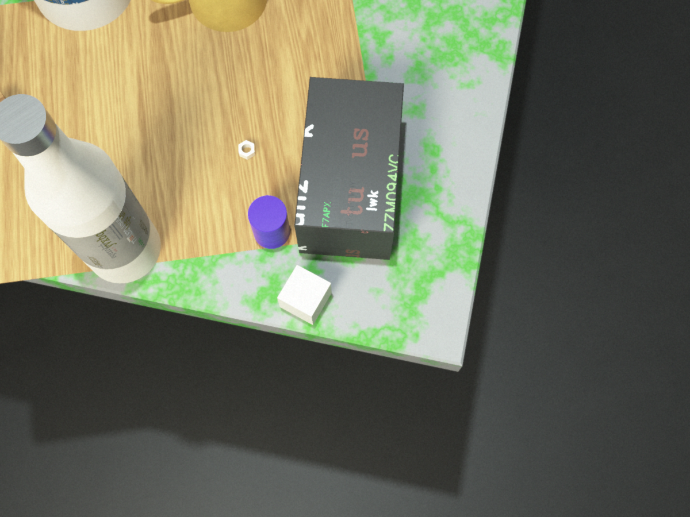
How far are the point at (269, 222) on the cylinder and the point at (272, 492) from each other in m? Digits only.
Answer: 0.71
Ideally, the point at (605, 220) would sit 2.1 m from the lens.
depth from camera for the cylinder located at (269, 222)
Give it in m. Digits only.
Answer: 0.65
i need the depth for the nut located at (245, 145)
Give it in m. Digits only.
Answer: 0.71
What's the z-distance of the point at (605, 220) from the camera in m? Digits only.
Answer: 1.38
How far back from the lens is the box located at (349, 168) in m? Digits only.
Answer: 0.64
